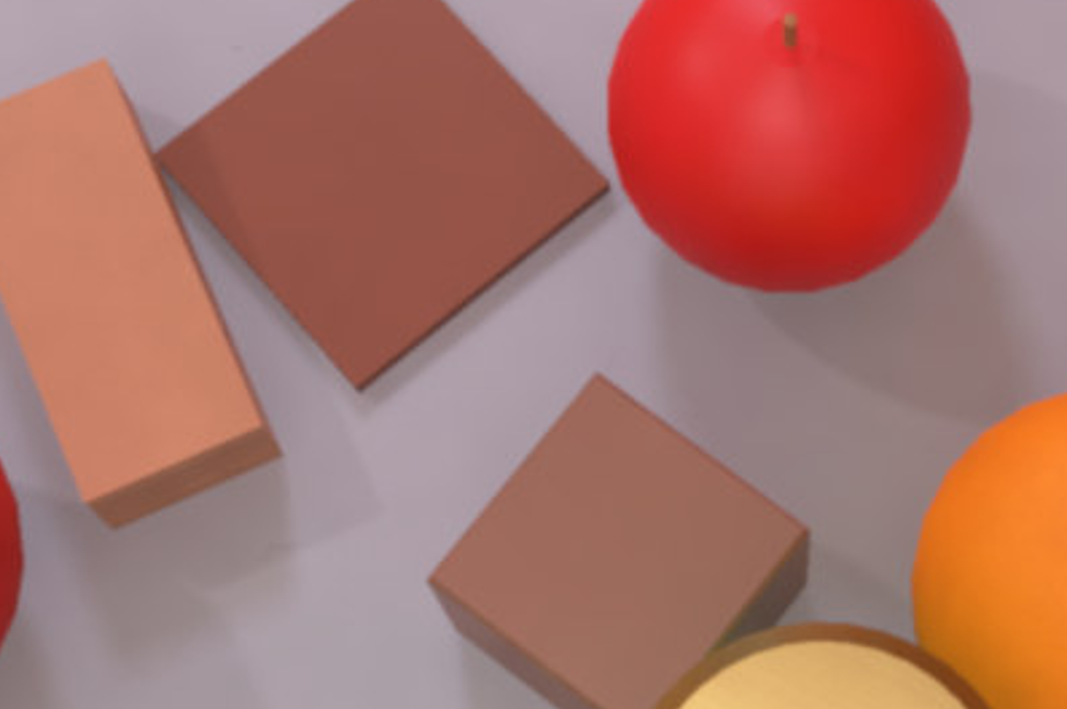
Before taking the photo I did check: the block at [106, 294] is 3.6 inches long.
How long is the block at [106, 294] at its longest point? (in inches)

3.6 inches

